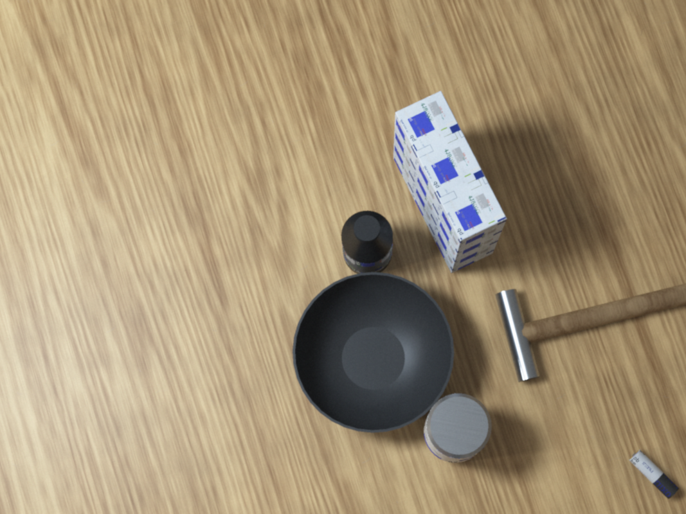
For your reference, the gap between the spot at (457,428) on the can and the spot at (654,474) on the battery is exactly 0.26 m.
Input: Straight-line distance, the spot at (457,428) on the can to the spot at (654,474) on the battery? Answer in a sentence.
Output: It comes to 0.26 m.
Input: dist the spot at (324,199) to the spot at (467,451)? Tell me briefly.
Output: 0.38 m
